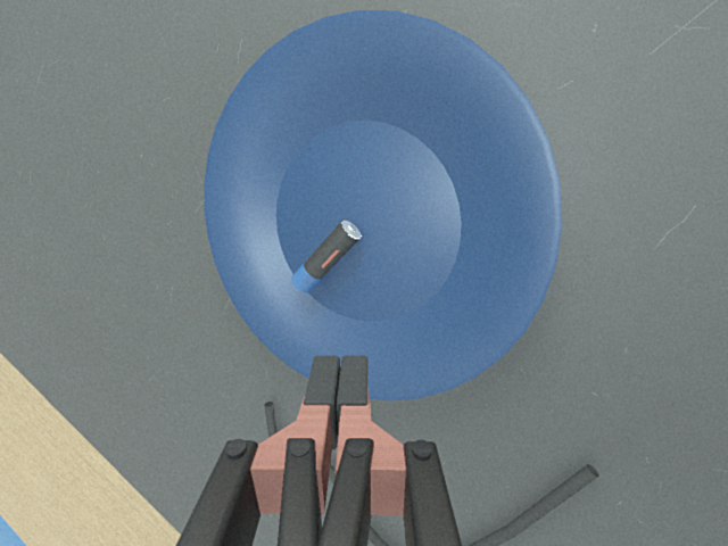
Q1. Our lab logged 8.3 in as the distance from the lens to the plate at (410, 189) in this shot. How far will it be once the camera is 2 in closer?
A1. 6.3 in

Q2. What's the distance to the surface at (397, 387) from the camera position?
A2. About 9.1 in

